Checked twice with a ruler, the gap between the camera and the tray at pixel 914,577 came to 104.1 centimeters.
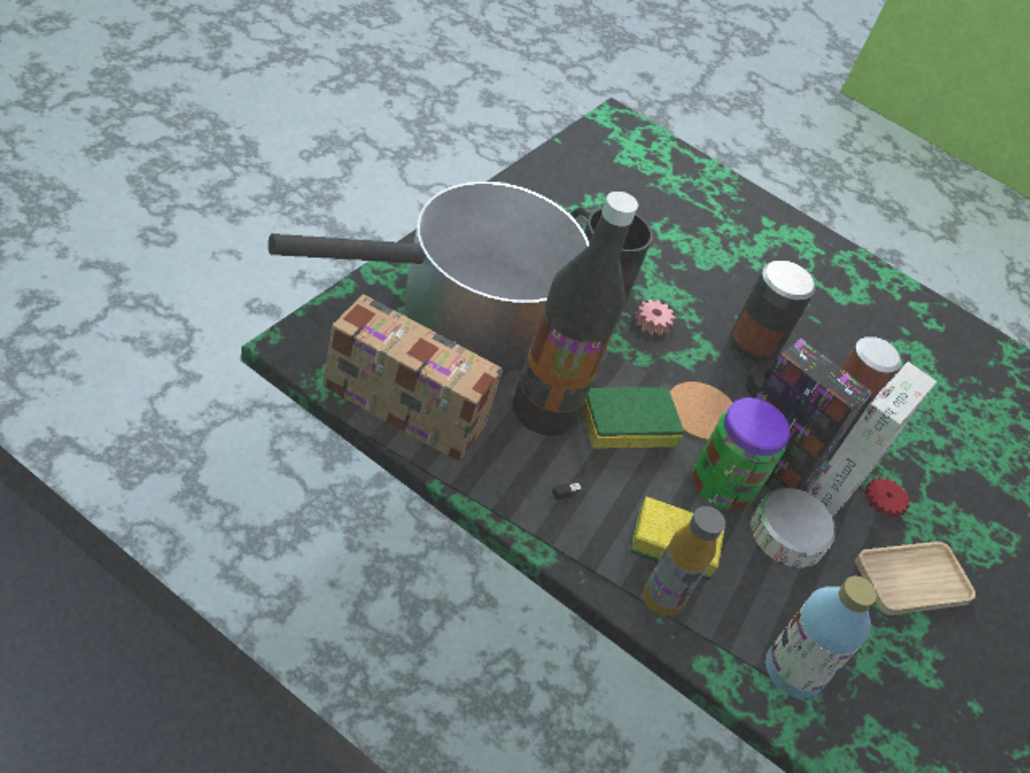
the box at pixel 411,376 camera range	97.3 centimeters
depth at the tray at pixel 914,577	104.1 centimeters
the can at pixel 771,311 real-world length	11.2 centimeters
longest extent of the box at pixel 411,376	15.5 centimeters
